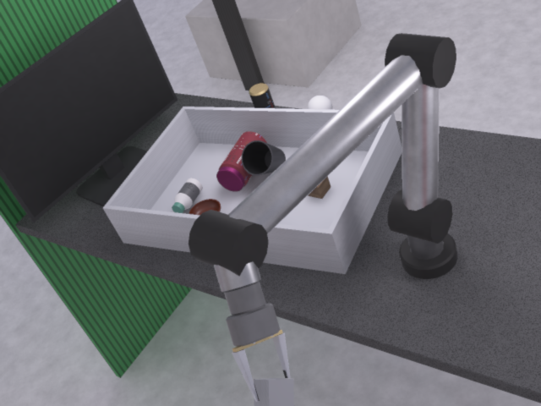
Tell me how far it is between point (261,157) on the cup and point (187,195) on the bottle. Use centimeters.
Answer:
21 centimeters
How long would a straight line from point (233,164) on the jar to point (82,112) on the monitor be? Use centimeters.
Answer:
43.1 centimeters
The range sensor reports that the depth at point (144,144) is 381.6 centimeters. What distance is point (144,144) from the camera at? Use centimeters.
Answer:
381.6 centimeters
